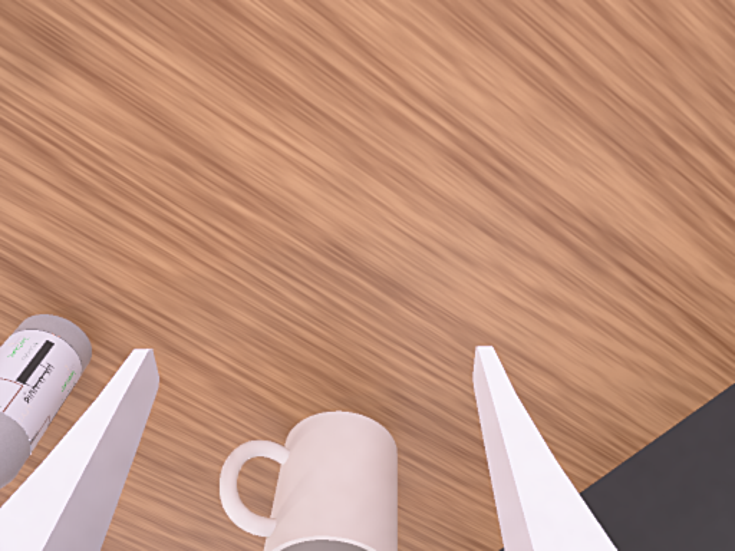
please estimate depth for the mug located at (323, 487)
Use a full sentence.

The camera depth at the mug located at (323, 487) is 35.7 centimeters.

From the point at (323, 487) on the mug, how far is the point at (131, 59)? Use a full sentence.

The Euclidean distance from the point at (323, 487) on the mug to the point at (131, 59) measures 24.4 centimeters.

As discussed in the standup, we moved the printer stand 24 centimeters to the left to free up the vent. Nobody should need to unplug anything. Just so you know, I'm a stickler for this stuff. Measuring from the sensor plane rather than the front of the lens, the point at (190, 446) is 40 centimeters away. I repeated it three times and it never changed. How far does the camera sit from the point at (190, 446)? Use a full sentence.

The camera depth at the point at (190, 446) is 40 centimeters.

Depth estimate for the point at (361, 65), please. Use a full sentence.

The distance between the lens and the point at (361, 65) is 27.2 centimeters.

